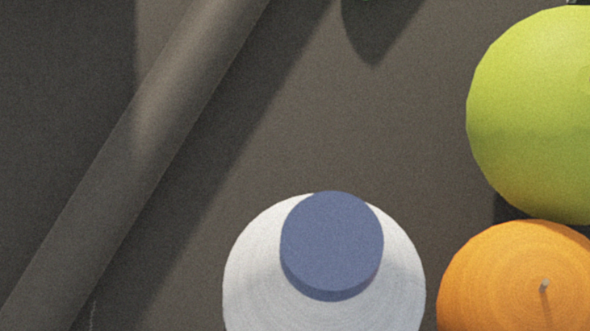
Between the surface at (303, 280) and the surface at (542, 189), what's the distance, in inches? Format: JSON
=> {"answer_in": 6.6}
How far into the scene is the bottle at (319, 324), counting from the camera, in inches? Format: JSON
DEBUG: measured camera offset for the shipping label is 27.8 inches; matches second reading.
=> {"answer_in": 25.4}
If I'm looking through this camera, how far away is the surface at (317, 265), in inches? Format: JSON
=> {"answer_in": 24.4}
